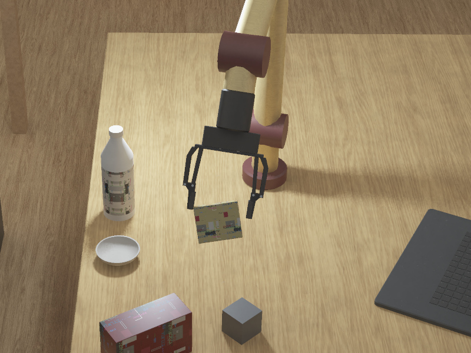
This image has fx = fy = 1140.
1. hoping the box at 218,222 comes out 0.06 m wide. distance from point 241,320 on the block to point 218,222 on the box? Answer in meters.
0.19 m
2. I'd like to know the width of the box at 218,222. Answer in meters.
0.08 m
